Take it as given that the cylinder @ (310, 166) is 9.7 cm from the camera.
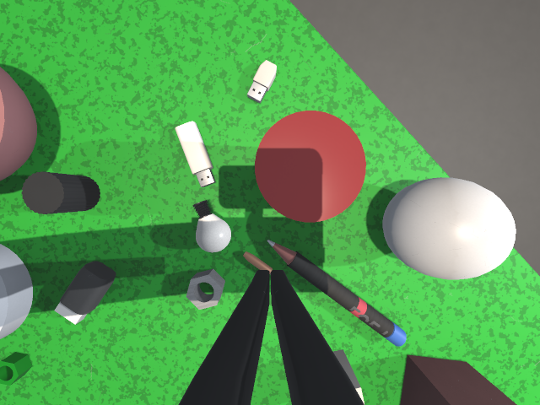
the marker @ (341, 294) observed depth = 16.3 cm.
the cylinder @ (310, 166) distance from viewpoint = 9.7 cm.
